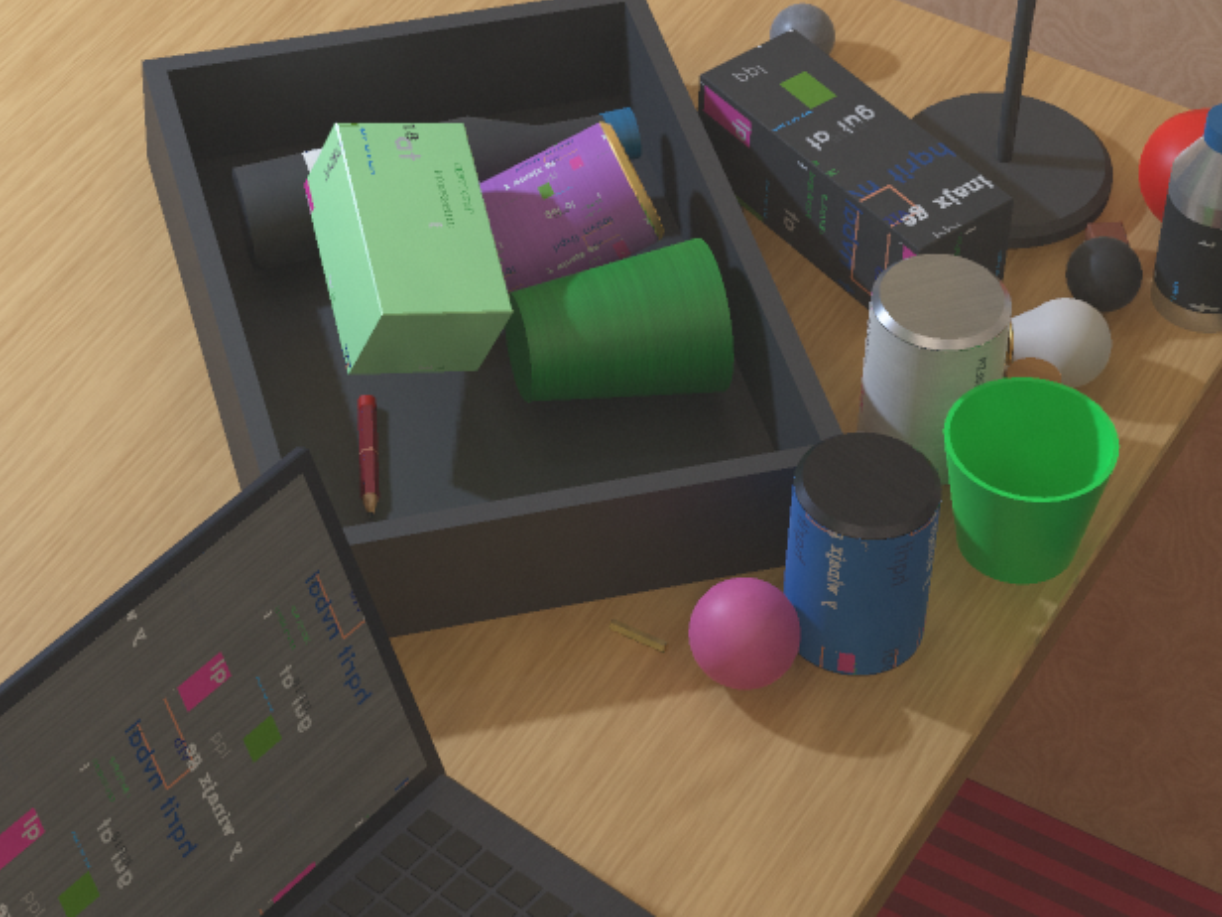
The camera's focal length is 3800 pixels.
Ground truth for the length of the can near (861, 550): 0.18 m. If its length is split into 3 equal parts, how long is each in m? 0.06 m.
